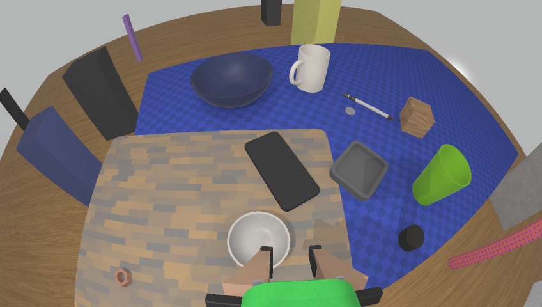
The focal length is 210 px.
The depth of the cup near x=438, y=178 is 24 centimeters.
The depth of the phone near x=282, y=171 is 33 centimeters.
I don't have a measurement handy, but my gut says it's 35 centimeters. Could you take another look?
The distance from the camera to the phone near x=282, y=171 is 33 centimeters.
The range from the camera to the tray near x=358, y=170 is 34 centimeters.
